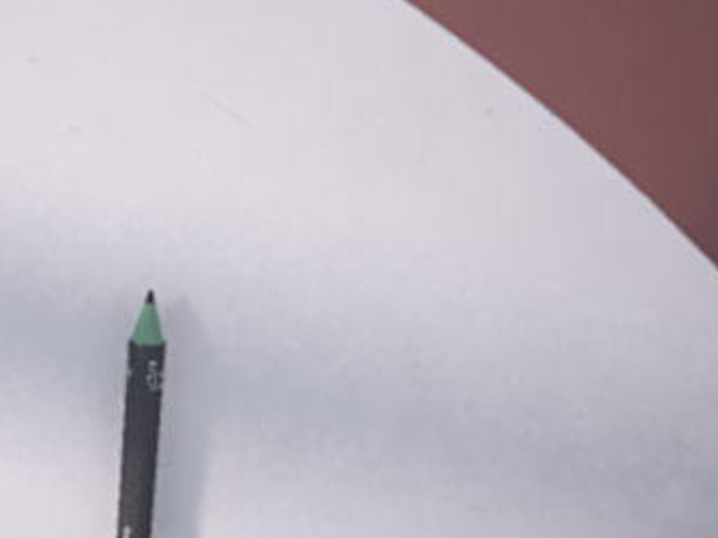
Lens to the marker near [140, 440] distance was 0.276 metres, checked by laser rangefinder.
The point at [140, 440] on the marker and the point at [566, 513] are 0.208 metres apart.
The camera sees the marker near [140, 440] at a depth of 0.276 metres.
